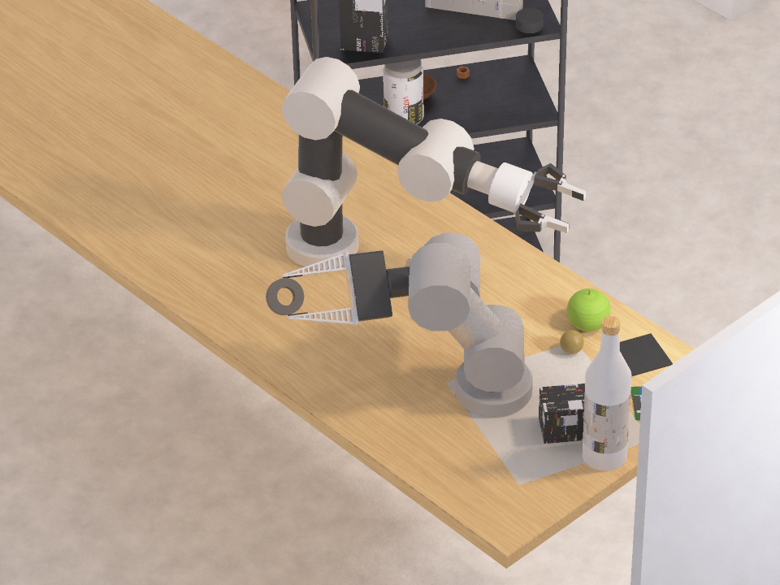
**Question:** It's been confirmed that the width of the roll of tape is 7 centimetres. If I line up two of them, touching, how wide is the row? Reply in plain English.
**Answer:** It works out to 14 centimetres.

